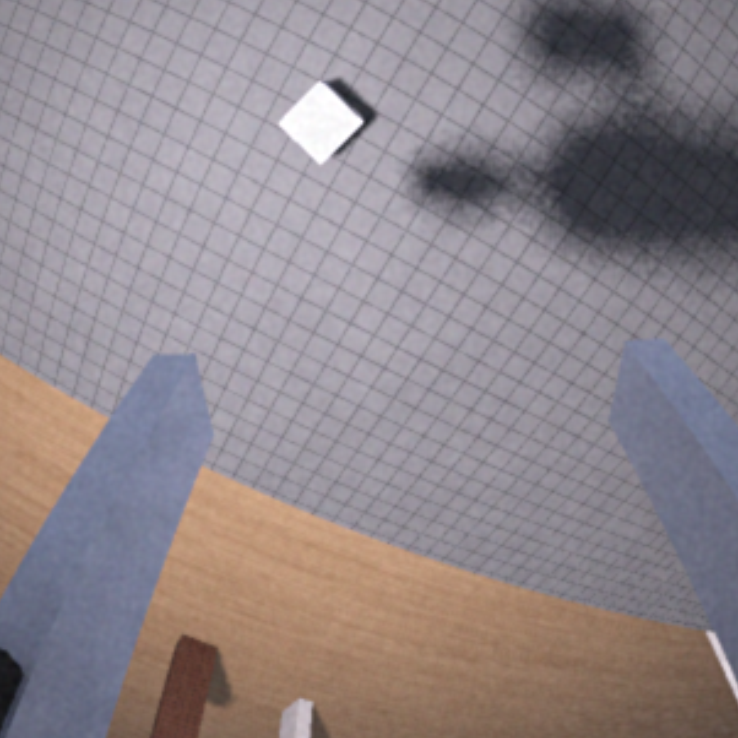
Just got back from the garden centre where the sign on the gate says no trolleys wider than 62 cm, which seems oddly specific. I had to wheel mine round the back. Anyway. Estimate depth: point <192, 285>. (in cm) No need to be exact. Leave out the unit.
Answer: 36
